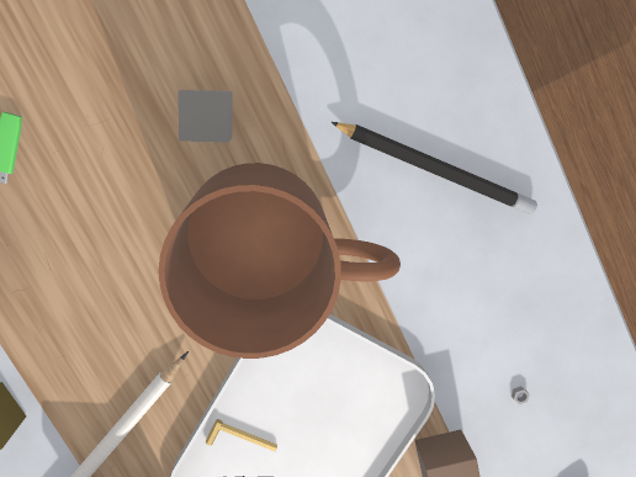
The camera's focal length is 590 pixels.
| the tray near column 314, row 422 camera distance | 399 mm. |
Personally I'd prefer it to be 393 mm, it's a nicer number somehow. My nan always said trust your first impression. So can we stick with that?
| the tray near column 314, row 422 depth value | 399 mm. |
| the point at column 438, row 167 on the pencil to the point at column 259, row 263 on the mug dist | 124 mm. |
